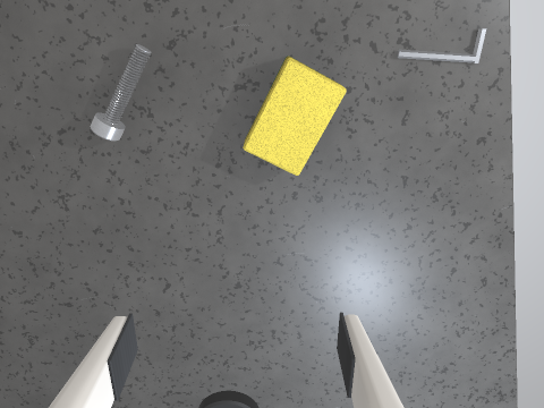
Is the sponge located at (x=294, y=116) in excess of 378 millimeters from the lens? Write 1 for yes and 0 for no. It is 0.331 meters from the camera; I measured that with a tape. 0
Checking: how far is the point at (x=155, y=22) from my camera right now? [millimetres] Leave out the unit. 330
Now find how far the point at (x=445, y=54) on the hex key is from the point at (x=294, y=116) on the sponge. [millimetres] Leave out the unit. 132
